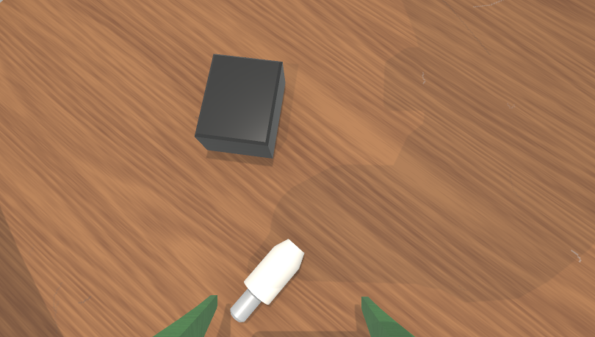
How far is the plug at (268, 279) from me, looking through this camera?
152 mm

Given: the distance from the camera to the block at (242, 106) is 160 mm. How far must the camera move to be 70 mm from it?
90 mm

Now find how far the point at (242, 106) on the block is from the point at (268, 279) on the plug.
79 mm

